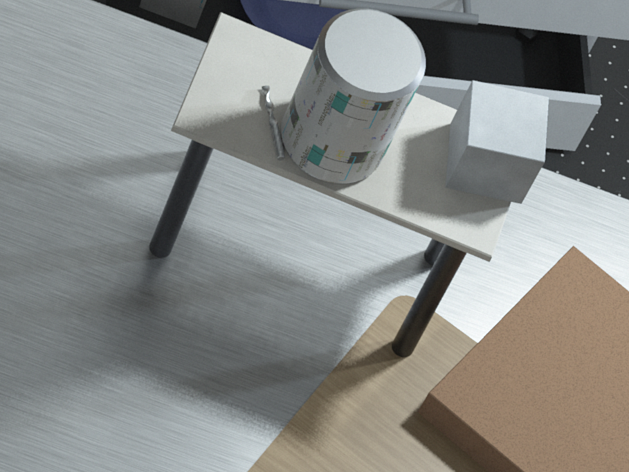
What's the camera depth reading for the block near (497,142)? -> 8 feet
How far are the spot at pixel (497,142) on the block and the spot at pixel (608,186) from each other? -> 4.8 feet
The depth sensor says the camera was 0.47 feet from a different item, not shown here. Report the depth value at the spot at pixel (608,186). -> 12.8 feet
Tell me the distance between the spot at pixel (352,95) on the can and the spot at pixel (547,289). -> 1 foot
